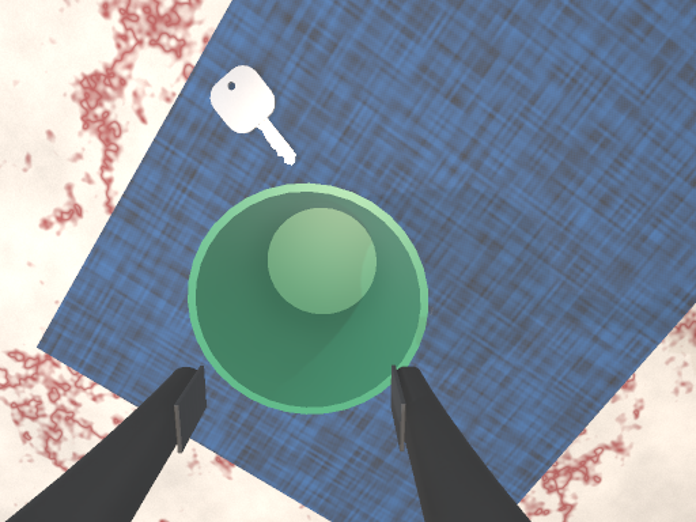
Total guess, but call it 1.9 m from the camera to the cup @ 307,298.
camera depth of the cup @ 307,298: 0.26 m
